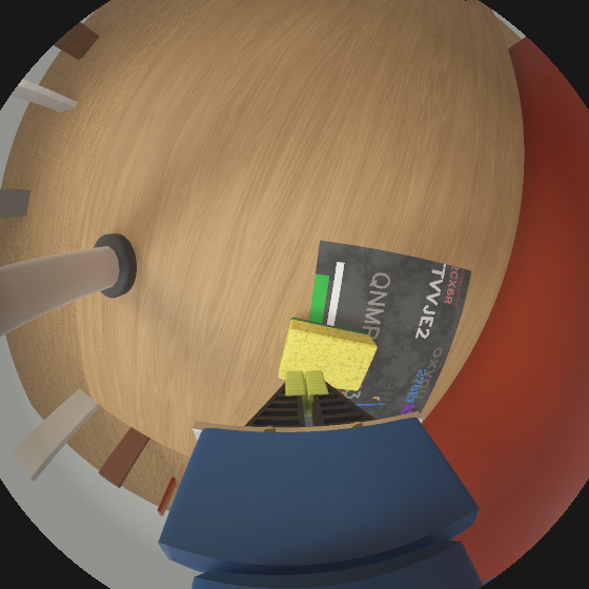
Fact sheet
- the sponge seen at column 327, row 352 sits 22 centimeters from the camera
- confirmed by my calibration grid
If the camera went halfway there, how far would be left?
11 centimeters
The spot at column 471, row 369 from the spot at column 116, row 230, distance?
85.7 centimeters
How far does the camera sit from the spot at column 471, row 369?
45.1 centimeters
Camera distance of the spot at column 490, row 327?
43.2 centimeters
